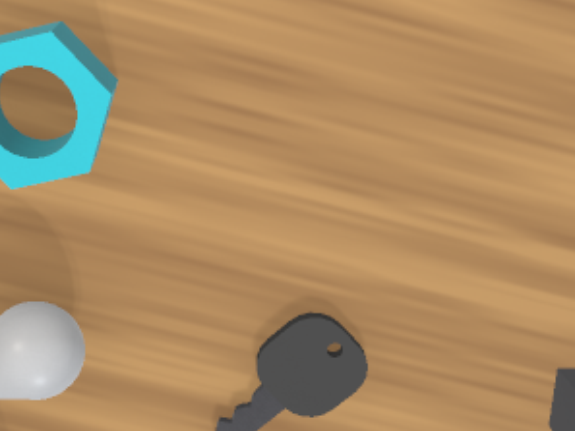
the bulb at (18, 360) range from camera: 244 mm
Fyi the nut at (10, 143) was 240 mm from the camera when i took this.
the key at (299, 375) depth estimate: 271 mm
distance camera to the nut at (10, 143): 240 mm
